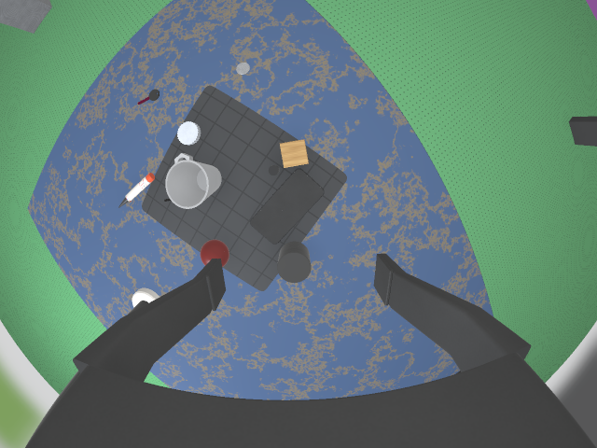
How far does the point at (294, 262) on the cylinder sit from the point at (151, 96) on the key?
about 43.7 cm
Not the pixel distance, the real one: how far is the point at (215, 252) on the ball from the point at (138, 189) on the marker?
about 21.5 cm
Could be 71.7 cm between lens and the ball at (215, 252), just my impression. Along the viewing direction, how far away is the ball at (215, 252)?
about 42.2 cm
